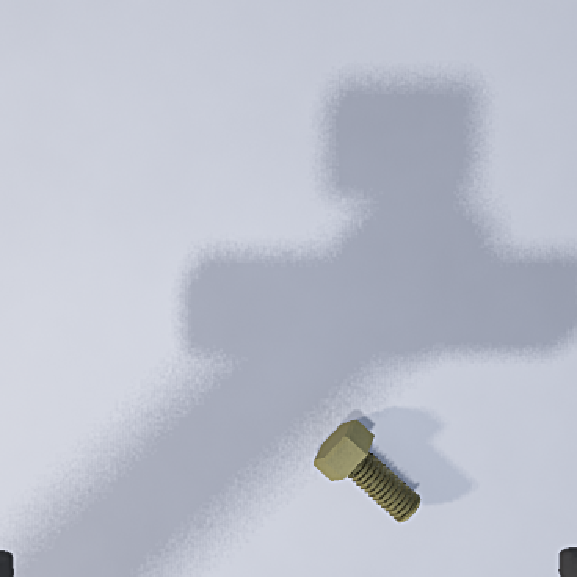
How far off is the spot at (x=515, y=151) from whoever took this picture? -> ~26cm
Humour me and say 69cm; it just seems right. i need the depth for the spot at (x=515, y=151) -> ~26cm
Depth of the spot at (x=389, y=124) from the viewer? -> ~26.1cm
